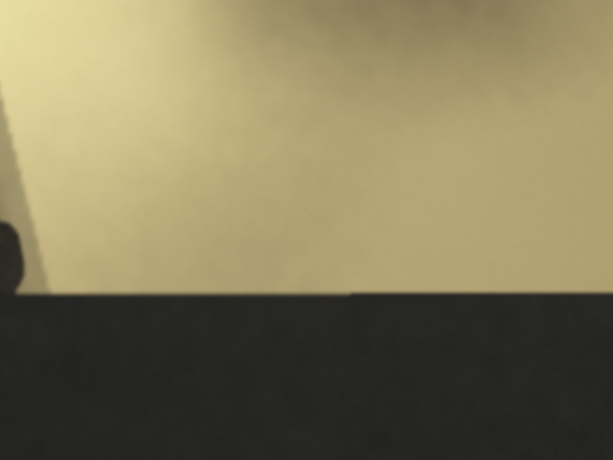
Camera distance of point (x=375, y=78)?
It's 20.3 centimetres away.
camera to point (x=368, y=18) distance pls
Looks like 19.6 centimetres.
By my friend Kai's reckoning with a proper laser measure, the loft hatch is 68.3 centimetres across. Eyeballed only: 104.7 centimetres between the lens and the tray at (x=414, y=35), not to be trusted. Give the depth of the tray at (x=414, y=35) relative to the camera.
That's 19.7 centimetres.
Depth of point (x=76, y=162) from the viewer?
It's 22.4 centimetres away.
